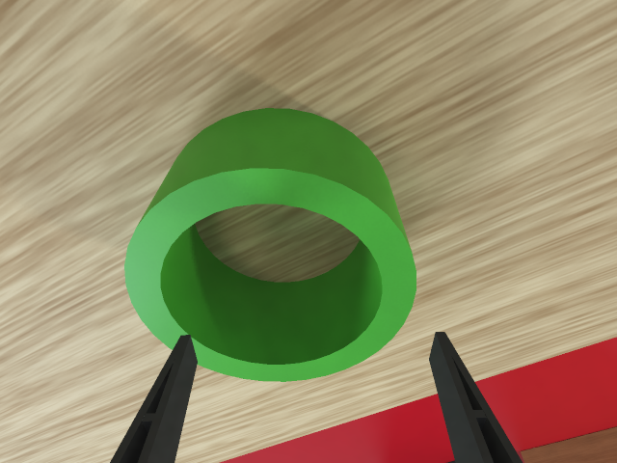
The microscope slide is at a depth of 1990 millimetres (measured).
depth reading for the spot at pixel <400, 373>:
248 millimetres
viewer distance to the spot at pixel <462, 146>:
162 millimetres
